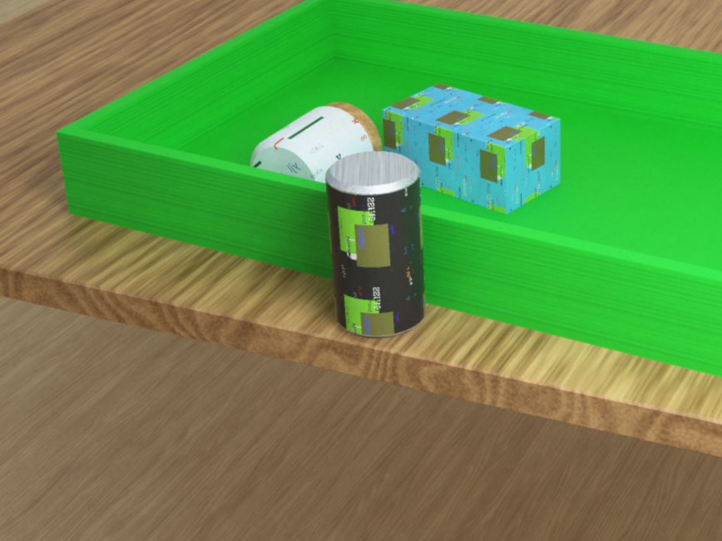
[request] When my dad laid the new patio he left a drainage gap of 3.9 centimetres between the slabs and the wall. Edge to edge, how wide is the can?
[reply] I'd put it at 6.4 centimetres.
